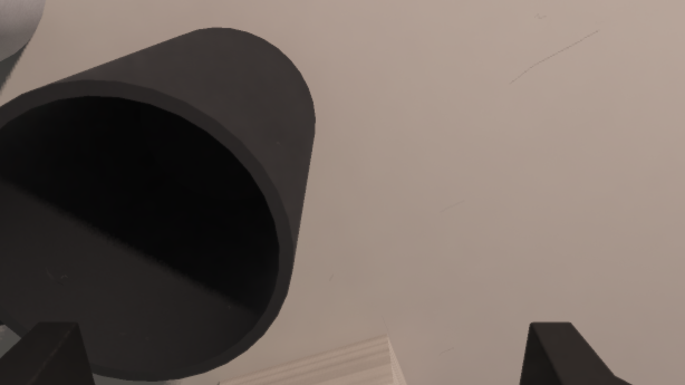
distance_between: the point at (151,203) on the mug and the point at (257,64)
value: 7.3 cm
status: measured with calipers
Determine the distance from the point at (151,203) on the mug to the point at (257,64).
It's 7.3 cm, as stated.
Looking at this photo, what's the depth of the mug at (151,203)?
19.4 cm from the camera.
